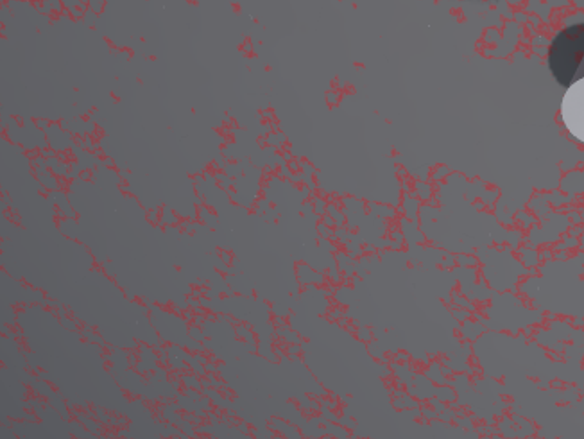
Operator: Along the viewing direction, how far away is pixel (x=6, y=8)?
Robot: 541 mm
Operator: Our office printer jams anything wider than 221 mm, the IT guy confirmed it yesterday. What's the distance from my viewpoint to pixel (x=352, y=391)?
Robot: 622 mm
